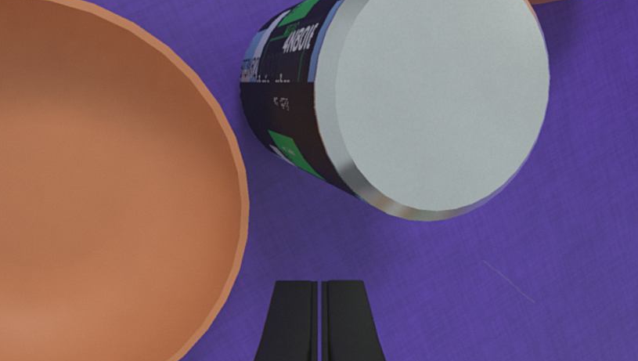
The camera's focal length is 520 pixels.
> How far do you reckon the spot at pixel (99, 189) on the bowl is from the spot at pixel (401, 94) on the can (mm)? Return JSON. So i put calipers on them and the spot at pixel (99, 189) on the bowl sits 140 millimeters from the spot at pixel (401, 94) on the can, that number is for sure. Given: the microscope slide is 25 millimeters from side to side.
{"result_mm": 140}
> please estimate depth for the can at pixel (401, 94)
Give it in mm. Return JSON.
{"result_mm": 137}
